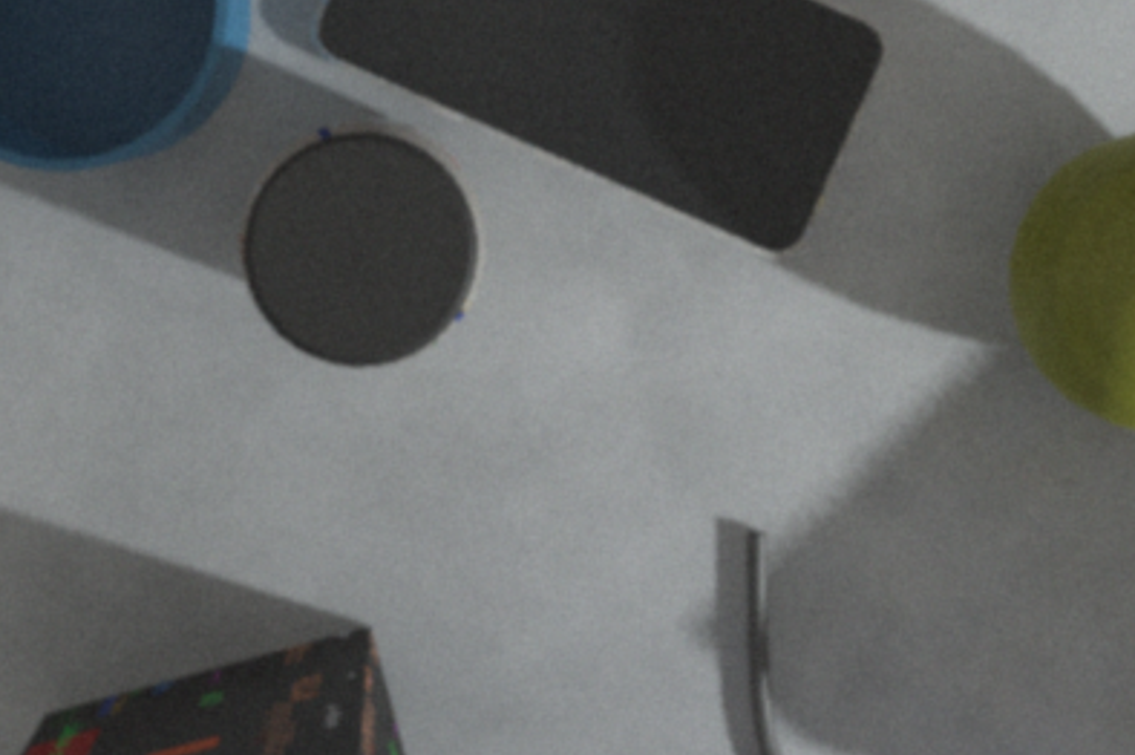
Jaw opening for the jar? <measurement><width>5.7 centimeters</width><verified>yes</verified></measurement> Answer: 5.7 centimeters
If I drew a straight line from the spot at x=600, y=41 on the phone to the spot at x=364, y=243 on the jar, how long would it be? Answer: I get 14.7 centimeters.
